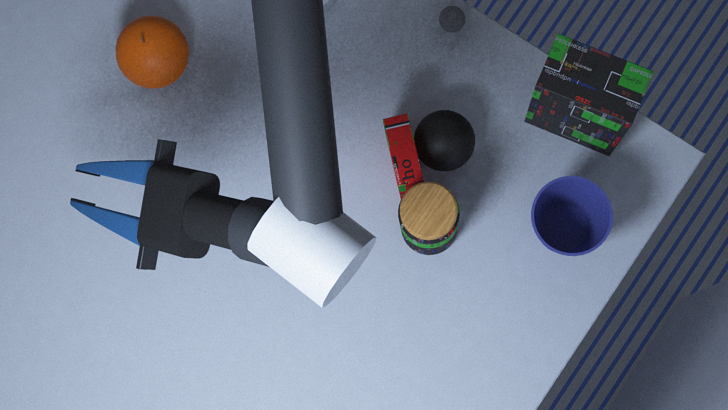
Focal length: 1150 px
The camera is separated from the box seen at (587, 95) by 1119 mm.
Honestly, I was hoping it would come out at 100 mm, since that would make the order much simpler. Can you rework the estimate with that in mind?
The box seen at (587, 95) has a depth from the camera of 1119 mm.
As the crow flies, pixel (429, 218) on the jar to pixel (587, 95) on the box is 195 mm.
